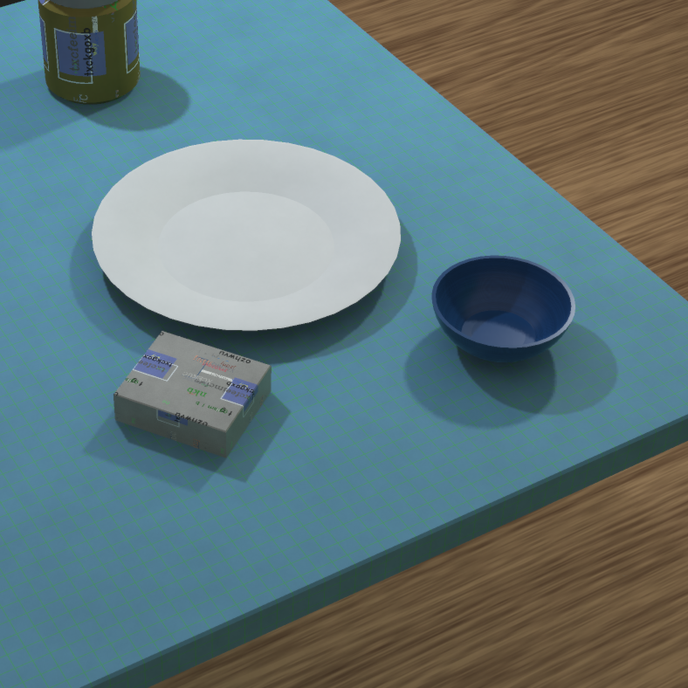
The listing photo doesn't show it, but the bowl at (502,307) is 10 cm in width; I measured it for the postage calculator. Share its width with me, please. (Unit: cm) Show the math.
Physical size = 10.0 cm (your figure)
There's nothing to calculate: the width is 10.0 cm.
